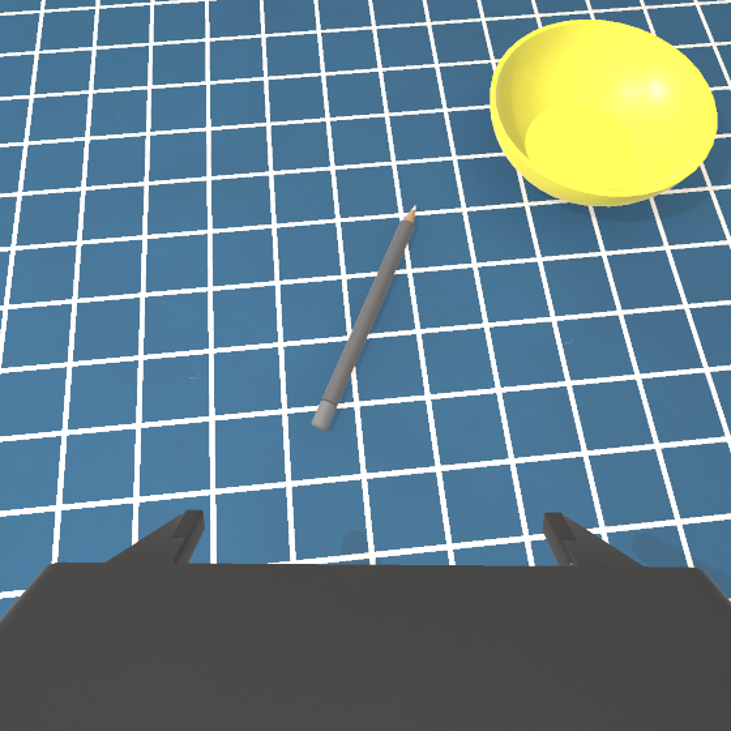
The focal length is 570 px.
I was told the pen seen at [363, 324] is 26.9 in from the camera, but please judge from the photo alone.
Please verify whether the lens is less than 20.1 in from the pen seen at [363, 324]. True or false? True
